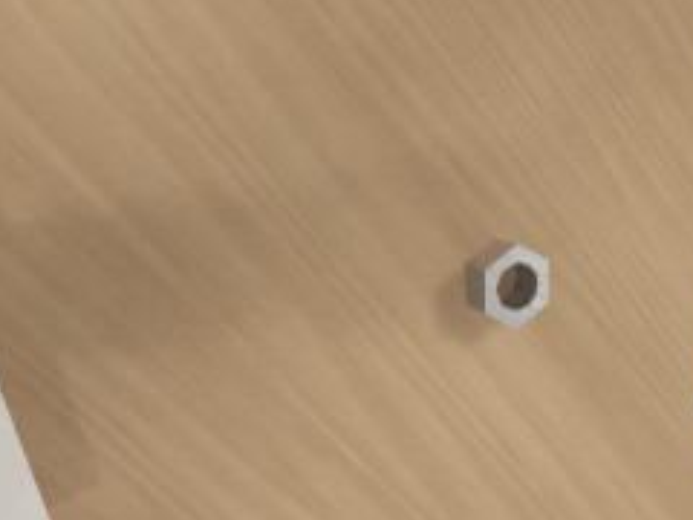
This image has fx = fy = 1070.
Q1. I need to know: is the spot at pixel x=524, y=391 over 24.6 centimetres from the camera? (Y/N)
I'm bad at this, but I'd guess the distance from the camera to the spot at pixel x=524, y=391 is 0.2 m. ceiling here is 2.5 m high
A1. N

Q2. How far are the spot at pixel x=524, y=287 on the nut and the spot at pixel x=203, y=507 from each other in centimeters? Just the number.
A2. 6.5

